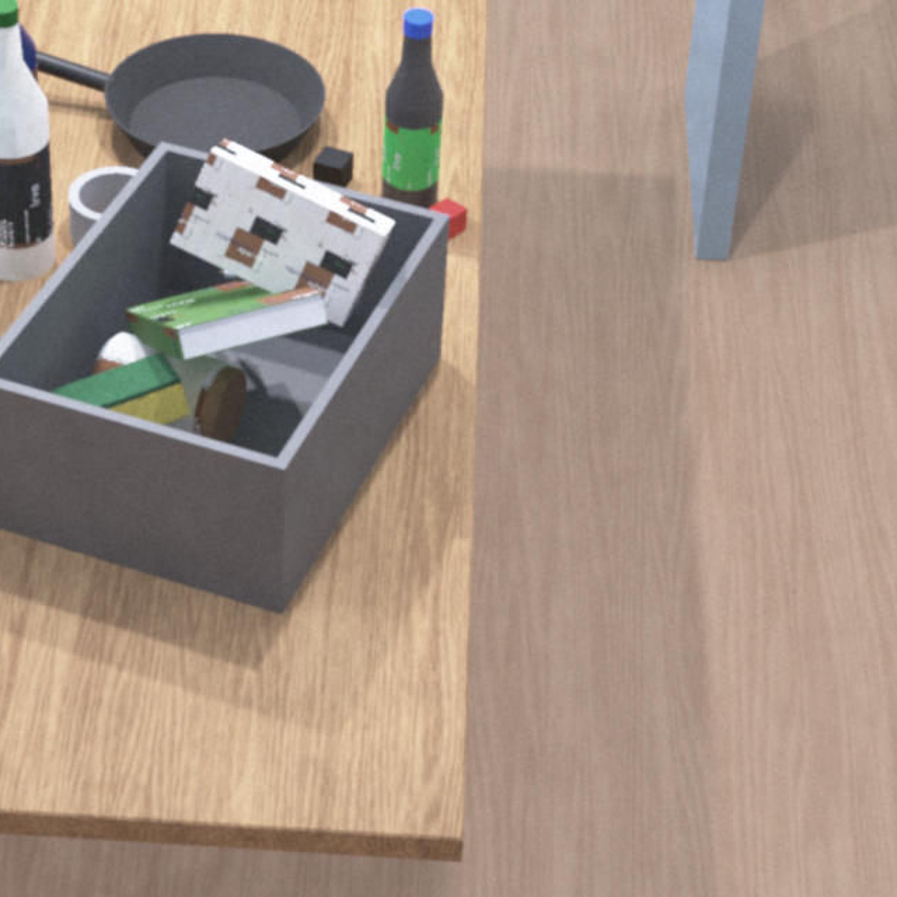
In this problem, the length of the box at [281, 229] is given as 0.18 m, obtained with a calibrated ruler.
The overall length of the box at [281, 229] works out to 0.18 m.
